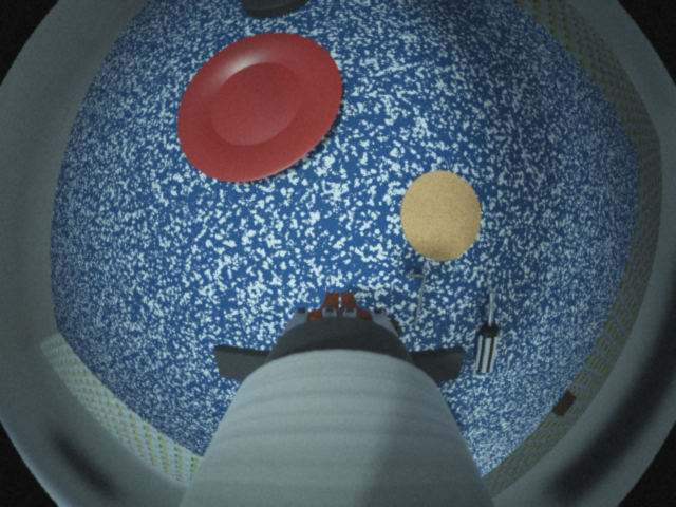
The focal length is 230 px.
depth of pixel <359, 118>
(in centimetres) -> 19.7 cm
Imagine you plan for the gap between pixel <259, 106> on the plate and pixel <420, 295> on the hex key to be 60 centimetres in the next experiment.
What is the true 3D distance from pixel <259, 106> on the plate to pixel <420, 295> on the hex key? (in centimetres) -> 24.8 cm
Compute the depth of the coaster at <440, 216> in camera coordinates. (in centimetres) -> 20.6 cm
